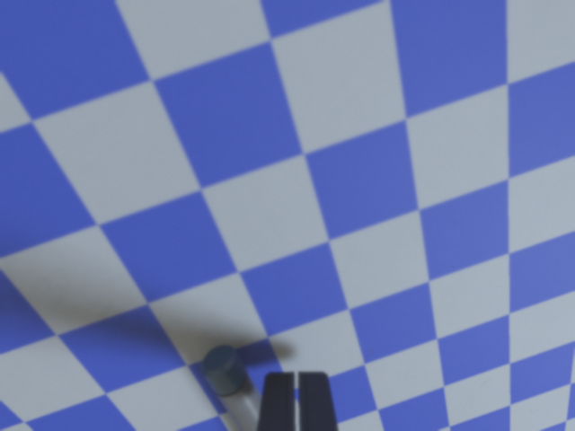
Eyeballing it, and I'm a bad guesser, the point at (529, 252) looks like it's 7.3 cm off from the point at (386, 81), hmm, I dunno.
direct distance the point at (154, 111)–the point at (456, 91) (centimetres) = 6.2
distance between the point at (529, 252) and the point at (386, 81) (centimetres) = 6.6
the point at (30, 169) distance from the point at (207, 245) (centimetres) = 3.8
